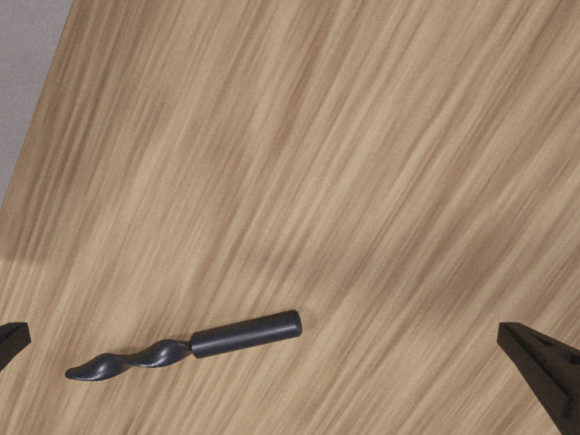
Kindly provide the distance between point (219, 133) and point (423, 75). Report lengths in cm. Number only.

7.4

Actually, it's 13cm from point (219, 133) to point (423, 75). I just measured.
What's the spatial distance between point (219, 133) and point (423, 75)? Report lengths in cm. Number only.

13

